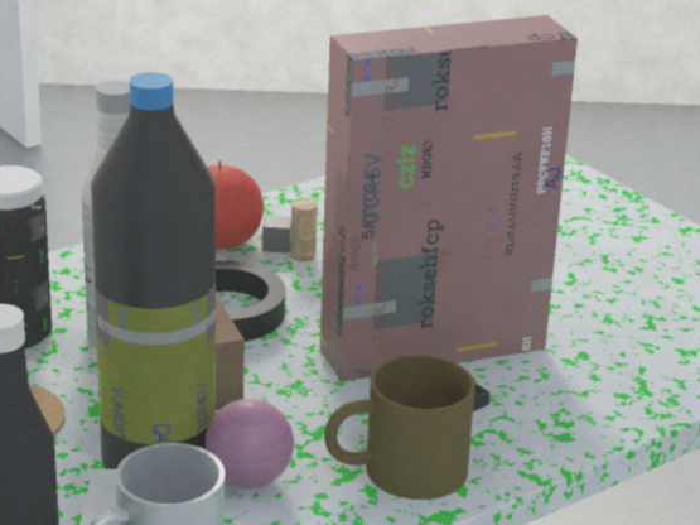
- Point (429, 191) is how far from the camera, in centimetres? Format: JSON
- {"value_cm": 137}
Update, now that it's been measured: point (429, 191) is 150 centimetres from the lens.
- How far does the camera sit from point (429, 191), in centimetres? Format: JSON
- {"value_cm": 150}
